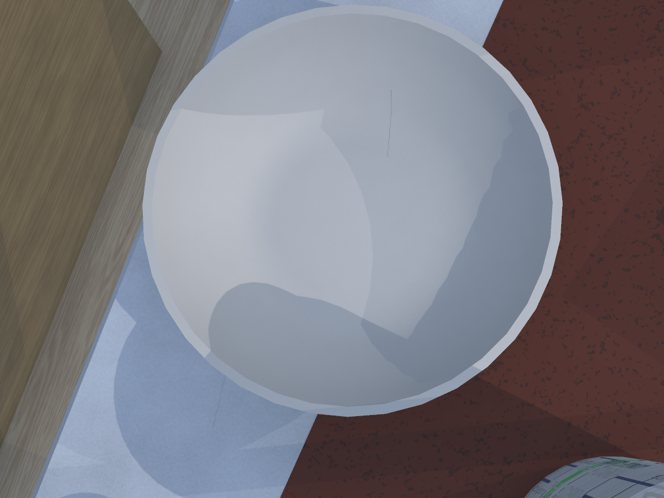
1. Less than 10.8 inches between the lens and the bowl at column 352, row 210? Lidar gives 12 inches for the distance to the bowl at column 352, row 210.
nope
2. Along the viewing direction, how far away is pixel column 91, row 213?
40.6 inches.
